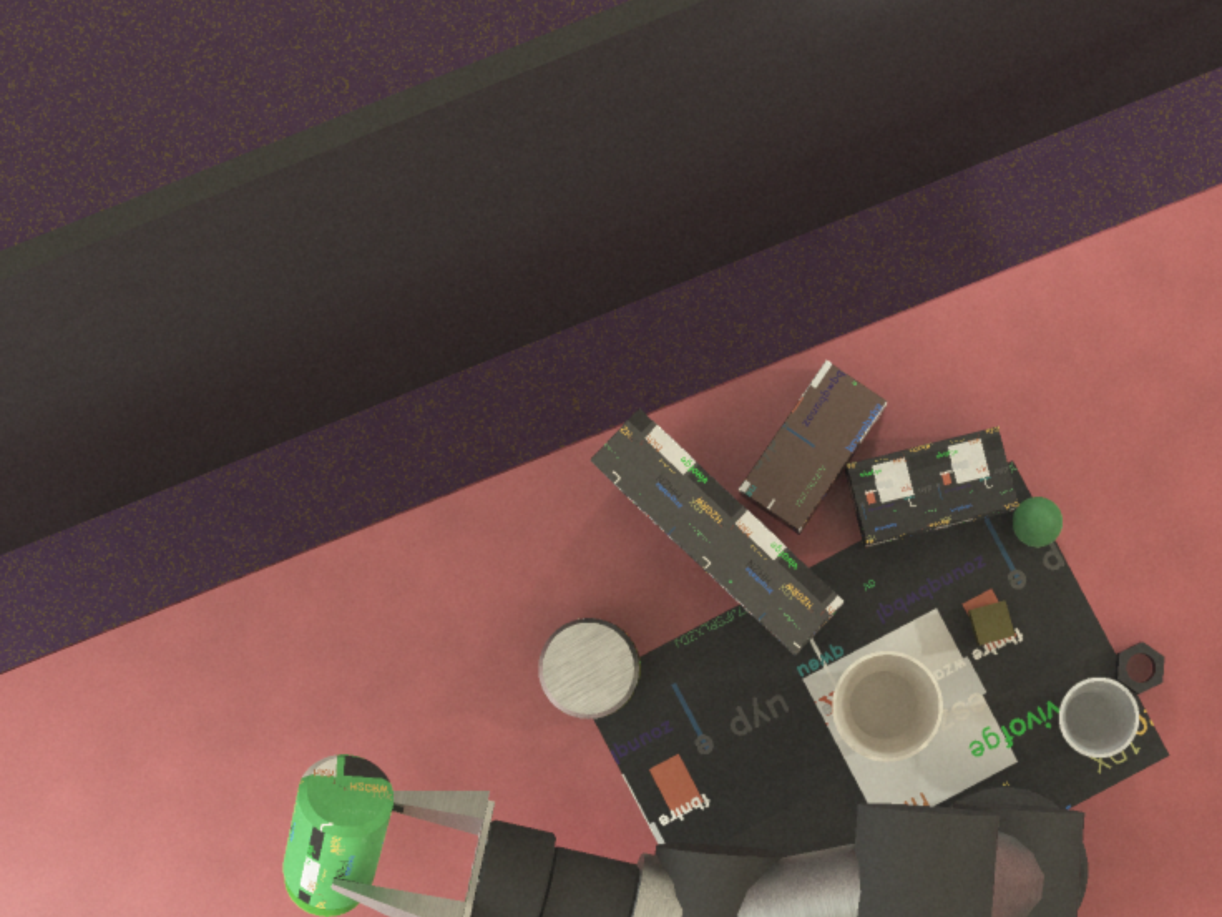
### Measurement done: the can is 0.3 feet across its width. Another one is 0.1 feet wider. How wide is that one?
0.4 feet

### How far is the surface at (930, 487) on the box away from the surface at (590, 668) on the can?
1.1 feet

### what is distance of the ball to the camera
7.7 feet

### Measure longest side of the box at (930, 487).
0.5 feet

